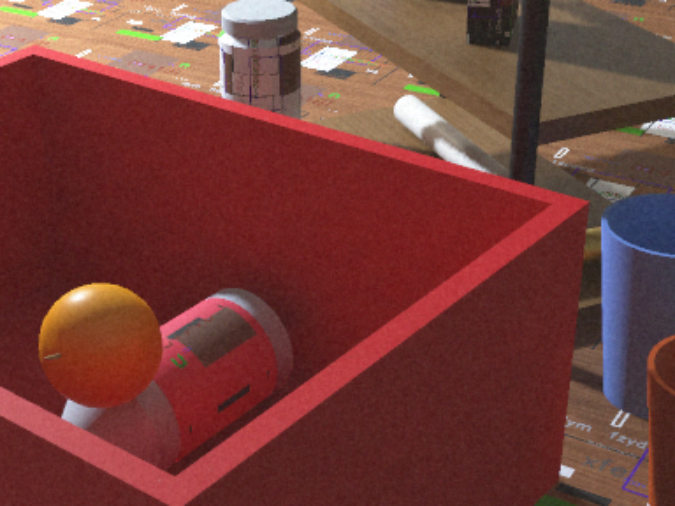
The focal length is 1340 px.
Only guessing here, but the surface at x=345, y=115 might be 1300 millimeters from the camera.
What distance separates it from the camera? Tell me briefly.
Approximately 1174 millimeters.
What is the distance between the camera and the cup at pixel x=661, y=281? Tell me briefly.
It's about 749 millimeters away.
